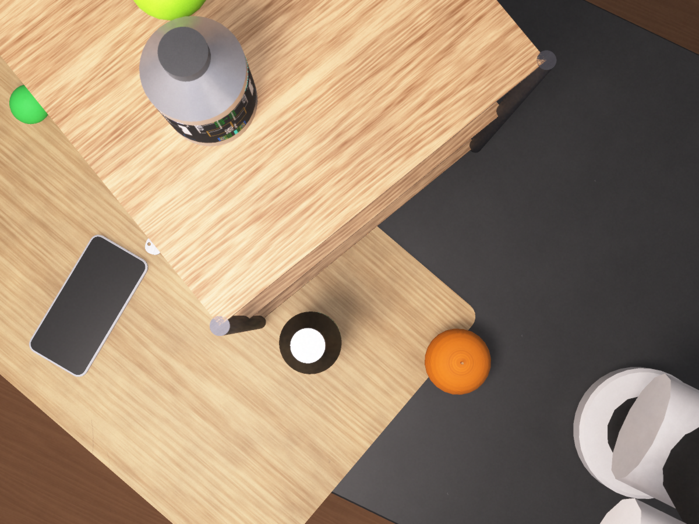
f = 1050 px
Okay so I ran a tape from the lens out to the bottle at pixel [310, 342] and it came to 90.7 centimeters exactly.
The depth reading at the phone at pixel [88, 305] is 112.8 centimeters.
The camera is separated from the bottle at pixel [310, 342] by 90.7 centimeters.
